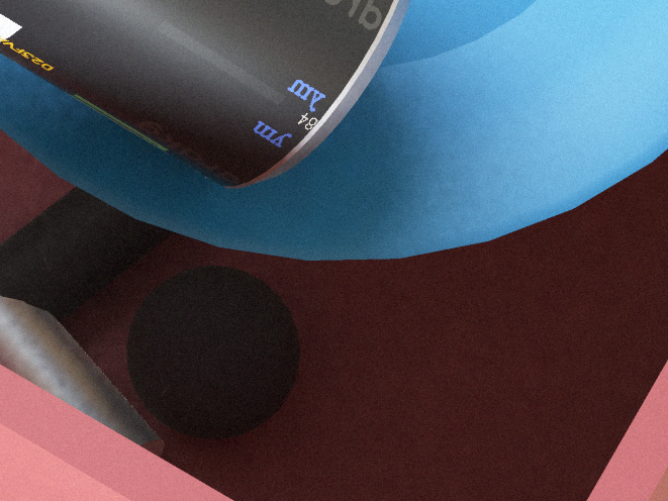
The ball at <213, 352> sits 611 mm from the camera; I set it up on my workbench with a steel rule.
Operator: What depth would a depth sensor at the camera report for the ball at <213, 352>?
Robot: 611 mm.
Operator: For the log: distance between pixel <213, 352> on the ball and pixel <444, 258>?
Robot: 85 mm.
